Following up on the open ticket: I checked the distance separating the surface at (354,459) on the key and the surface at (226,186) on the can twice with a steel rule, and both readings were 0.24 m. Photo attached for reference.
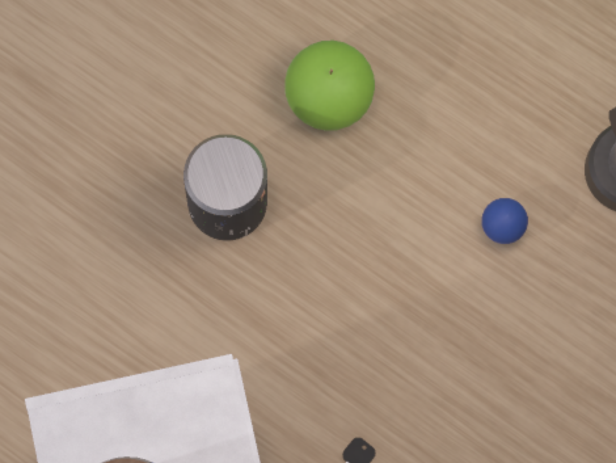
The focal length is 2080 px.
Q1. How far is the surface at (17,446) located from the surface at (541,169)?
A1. about 0.48 m

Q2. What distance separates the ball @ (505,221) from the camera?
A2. about 1.64 m

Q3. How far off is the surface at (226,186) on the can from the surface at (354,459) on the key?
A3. 0.24 m

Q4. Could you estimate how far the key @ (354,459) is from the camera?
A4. about 1.63 m

